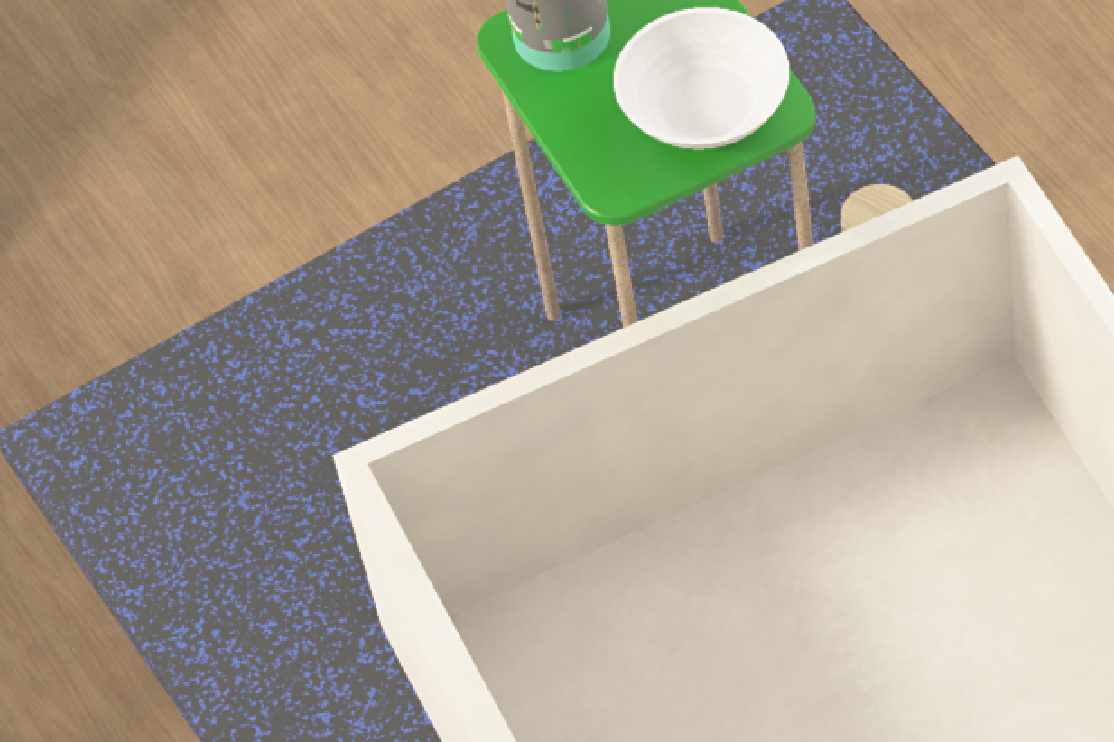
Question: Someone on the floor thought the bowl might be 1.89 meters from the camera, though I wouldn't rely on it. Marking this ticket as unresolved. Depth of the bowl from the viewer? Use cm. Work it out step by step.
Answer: True size ~ 9.0 cm
Edges: (614, 77), (788, 77)
Size in pixels = 788 - 614 = 174 px
Focal length ~ 4060 px
Depth = focal length * true size / size in pixels = 4060 * 9.0 / 174 = 210.0 cm
